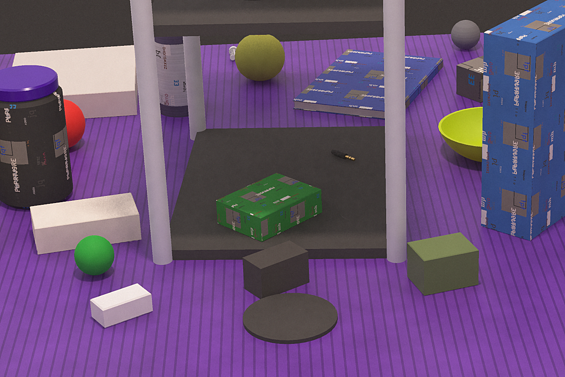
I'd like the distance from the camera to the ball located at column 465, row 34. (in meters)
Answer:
2.02 meters
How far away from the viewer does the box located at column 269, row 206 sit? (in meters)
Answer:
1.53 meters
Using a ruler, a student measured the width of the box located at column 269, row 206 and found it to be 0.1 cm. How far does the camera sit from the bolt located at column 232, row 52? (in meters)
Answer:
2.05 meters
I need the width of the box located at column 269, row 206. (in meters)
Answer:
0.1 cm can't be right. It looks like about 0.1 meters.
